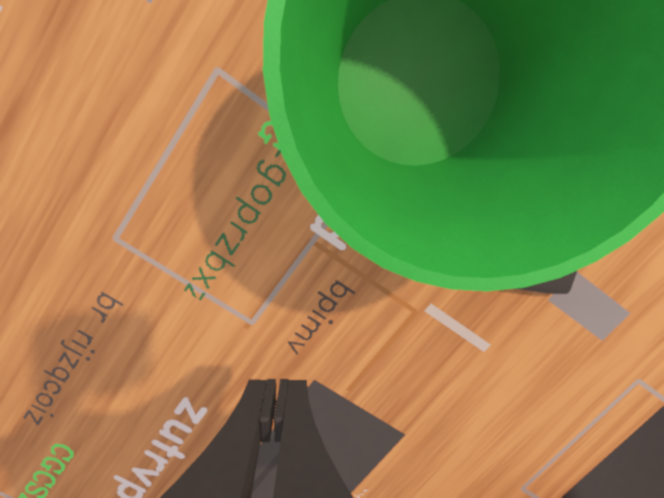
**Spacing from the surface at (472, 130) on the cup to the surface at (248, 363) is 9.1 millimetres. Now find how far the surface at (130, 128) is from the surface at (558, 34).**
It's about 139 millimetres.

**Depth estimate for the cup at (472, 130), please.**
Depth: 156 millimetres.

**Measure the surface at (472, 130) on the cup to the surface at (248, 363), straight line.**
About 129 millimetres, going by the photo. Is 9.1 millimetres a typo?

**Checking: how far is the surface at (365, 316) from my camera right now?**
Approximately 183 millimetres.

